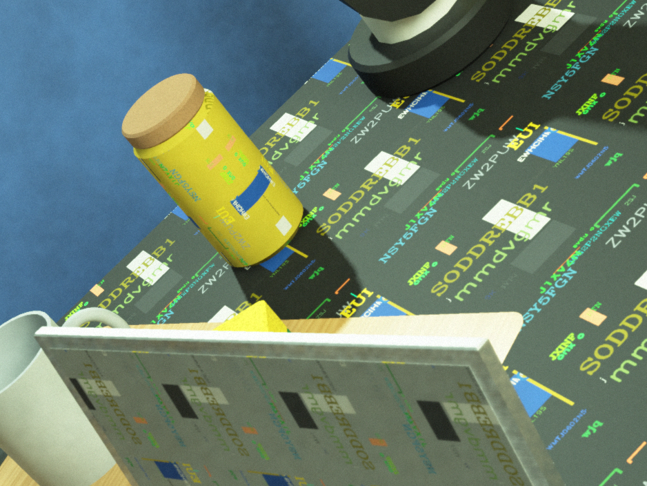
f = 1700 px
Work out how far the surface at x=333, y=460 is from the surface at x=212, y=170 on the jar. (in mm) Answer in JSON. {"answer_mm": 455}
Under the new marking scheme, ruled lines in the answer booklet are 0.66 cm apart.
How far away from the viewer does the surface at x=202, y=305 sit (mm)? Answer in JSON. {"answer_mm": 1286}
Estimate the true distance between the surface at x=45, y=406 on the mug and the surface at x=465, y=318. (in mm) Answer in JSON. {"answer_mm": 300}
